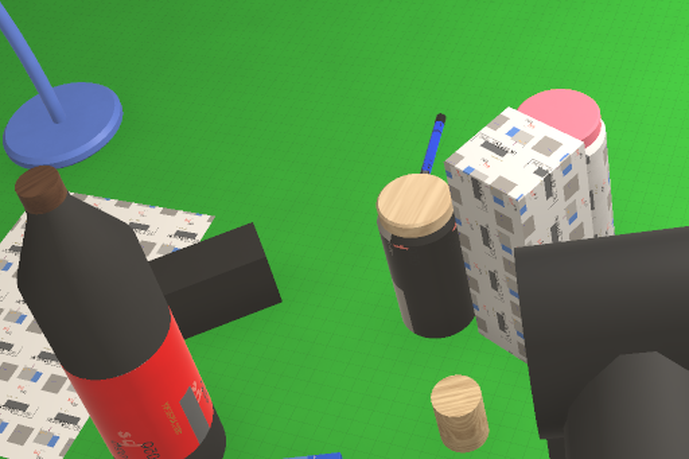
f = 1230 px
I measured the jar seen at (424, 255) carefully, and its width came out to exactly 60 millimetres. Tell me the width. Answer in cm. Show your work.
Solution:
True size = 6.0 cm (as stated)
No estimate is needed, so the answer is 6.0 cm.
